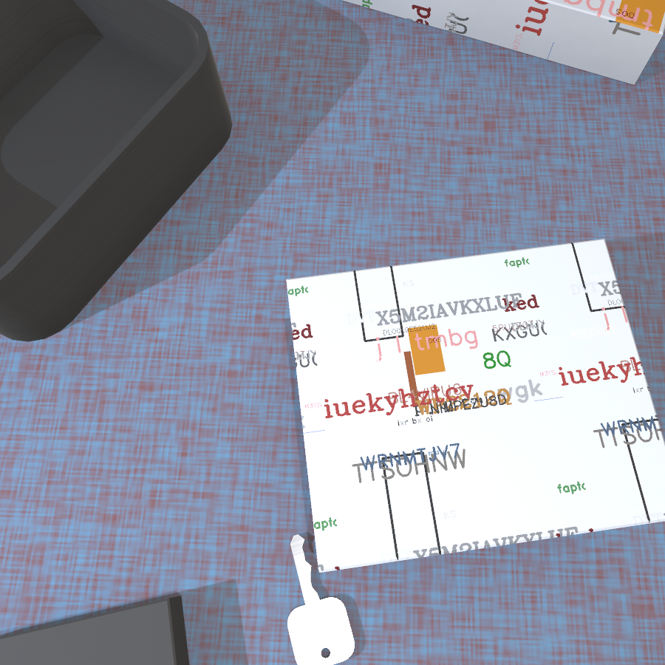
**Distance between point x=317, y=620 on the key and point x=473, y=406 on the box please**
4.9 inches

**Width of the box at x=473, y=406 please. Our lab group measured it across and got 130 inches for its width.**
It looks closer to 5 inches, so I'd double-check that 130 inches.

